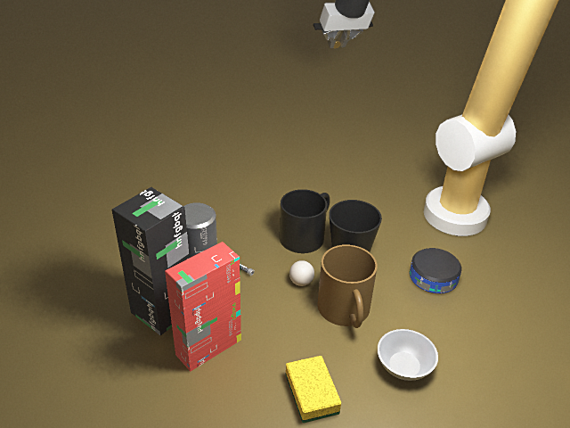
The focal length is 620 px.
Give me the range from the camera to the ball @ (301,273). 40.6 inches
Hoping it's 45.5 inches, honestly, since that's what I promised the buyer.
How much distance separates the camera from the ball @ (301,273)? 40.6 inches
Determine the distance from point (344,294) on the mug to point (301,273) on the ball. 4.2 inches
